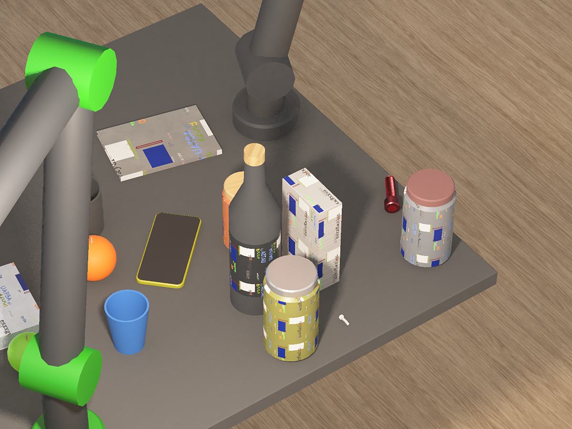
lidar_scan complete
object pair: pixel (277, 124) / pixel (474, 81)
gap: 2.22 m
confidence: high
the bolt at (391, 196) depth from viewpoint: 4.27 m
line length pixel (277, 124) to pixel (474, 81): 2.22 m
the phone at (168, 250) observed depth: 4.17 m
